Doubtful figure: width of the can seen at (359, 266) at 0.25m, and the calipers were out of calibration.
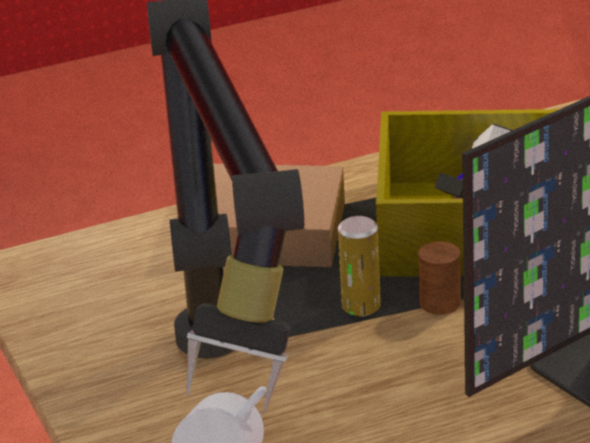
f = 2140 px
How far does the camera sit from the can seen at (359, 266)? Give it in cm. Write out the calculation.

True size ≈ 5.2 cm
Edge pixels: (339, 267), (378, 265)
Size in pixels = √((378 - 339)² + (267 - 265)²) = 39 px
Depth = focal length · true size / size in pixels = 2140 · 5.2 / 39 = 285.3 cm
